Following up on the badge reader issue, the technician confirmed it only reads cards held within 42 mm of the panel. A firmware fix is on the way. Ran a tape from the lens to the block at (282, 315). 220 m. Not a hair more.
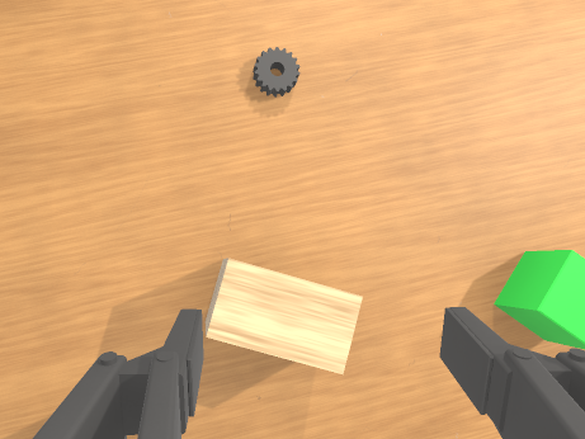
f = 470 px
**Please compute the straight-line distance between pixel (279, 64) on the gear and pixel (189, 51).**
54 mm

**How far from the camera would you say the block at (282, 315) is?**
That 220 m doesn't fit this picture. I'd estimate 217 mm.

